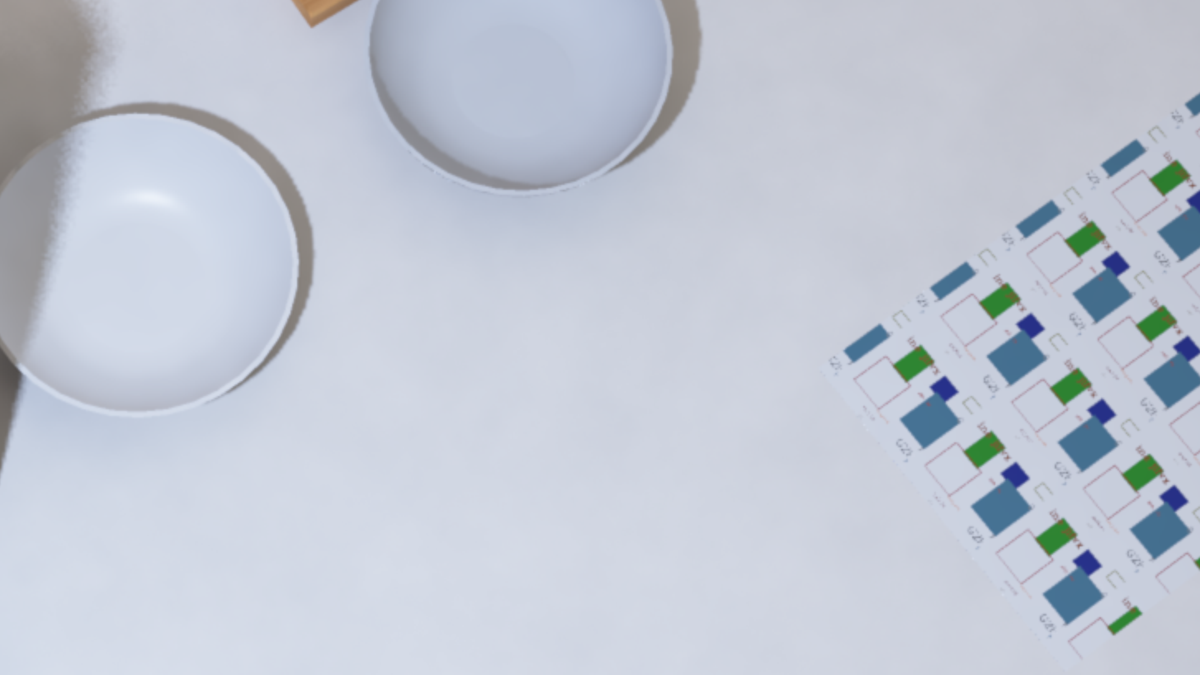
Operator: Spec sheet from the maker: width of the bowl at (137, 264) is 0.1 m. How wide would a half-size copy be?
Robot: That comes to 0.05 m.
